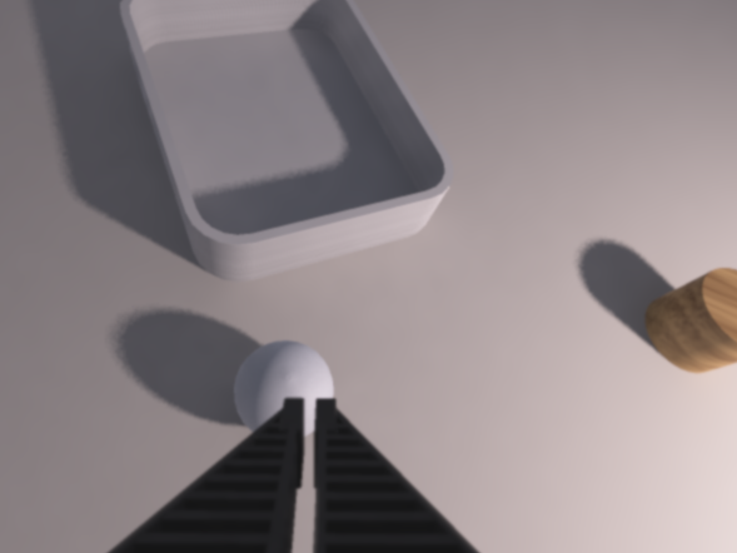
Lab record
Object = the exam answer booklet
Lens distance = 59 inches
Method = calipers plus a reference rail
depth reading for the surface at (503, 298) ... 10.7 inches
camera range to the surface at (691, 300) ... 10.3 inches
